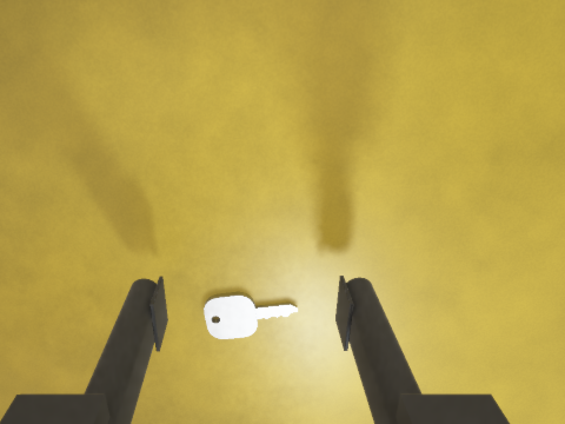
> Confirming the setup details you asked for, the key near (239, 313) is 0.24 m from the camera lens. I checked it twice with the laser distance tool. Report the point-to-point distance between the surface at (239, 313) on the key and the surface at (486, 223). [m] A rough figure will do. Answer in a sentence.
It comes to 0.15 m.
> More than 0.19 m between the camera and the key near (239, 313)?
Yes.
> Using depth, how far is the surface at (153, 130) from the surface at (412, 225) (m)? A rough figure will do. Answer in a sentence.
It comes to 0.15 m.
